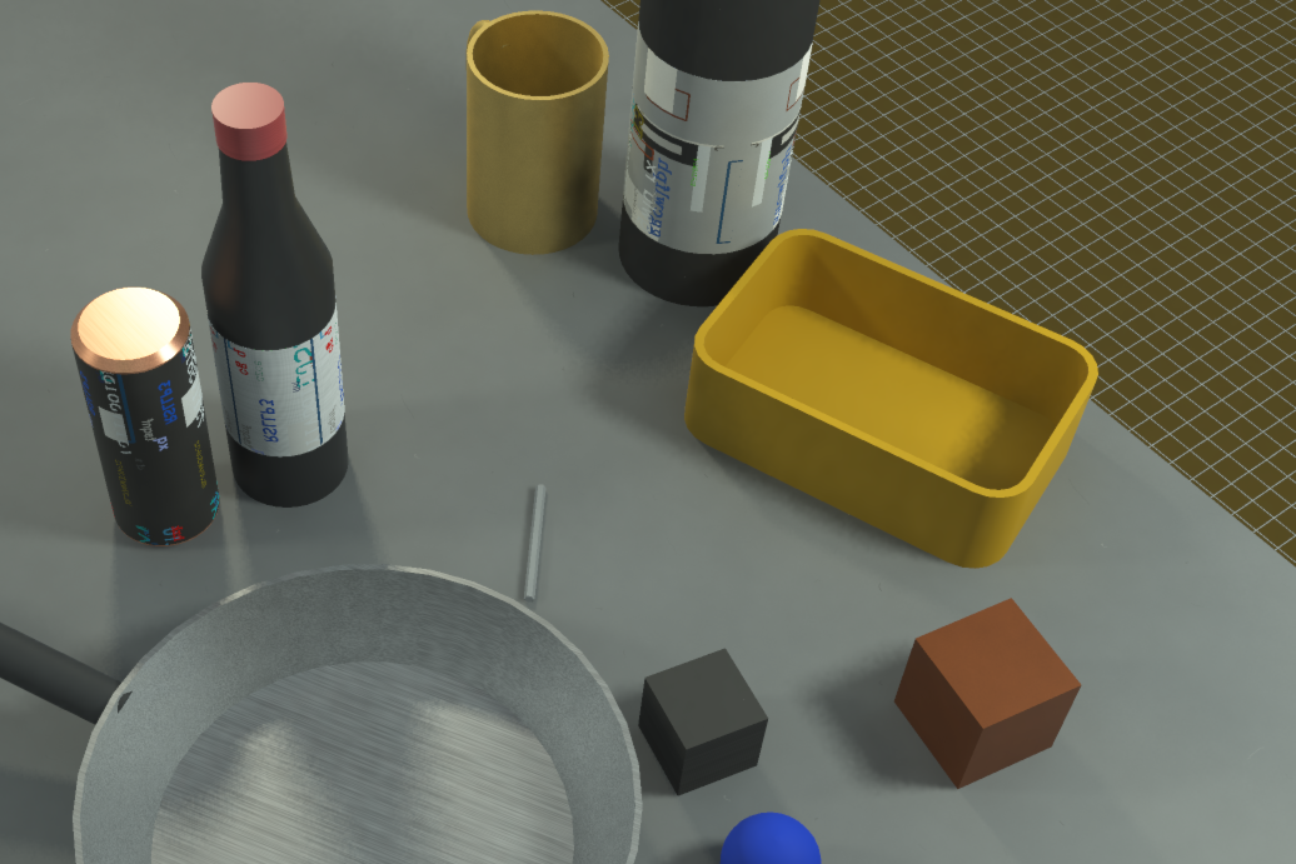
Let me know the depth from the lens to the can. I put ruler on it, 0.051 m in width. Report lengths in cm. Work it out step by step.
Physical span = 5.1 cm, as given
Edge pixels: (93, 427), (202, 405)
Span in the image = √((202 − 93)² + (427 − 405)²) = 111 px
Focal length ≈ 1830 px
Depth = focal length × physical span / span in the image = 1830 × 5.1 / 111 = 84.1 cm
